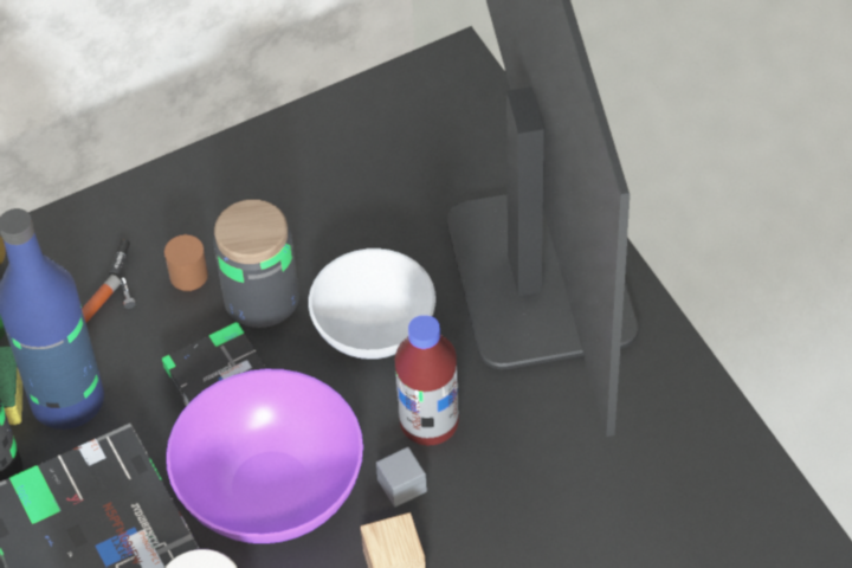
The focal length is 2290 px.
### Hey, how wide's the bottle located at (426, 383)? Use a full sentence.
The bottle located at (426, 383) measures 0.06 m across.

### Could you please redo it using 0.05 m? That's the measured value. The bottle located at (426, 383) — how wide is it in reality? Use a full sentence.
The width of the bottle located at (426, 383) is 0.05 m.

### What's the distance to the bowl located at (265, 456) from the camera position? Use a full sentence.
The camera sees the bowl located at (265, 456) at a depth of 1.99 m.

